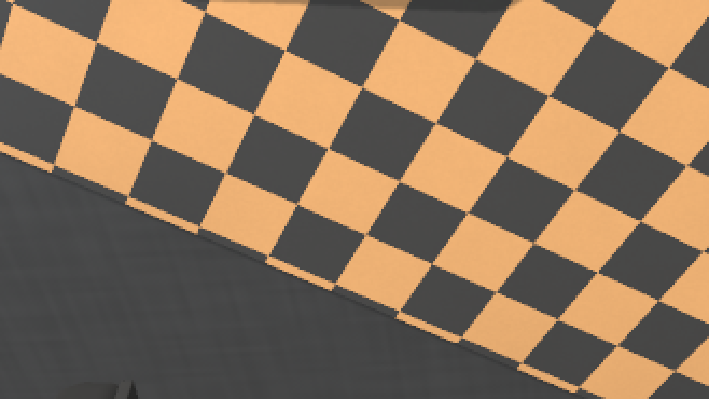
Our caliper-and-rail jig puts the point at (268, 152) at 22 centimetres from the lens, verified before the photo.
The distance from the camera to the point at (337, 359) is 25.8 centimetres.
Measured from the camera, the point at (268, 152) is 22 centimetres away.
